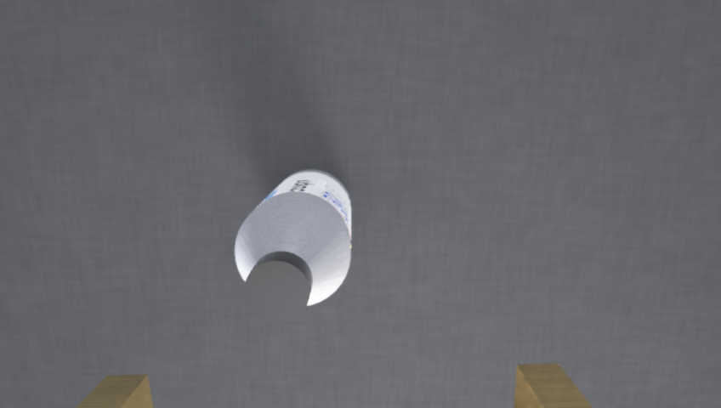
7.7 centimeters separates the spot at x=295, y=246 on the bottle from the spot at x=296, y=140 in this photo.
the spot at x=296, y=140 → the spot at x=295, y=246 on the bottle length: 7.7 centimeters
